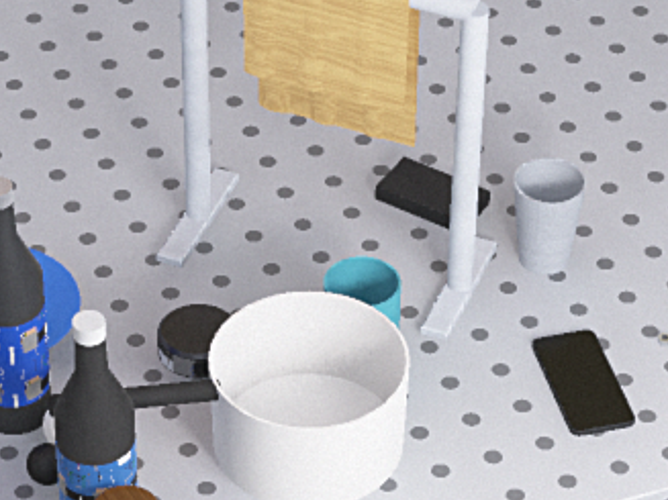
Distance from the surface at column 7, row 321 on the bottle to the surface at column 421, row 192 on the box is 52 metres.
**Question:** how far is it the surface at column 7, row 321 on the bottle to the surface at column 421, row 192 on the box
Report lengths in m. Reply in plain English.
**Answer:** Roughly 0.57 metres. The 52 metres figure must have the wrong number or unit.

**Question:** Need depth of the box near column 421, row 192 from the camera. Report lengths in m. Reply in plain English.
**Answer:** Approximately 3.28 metres.

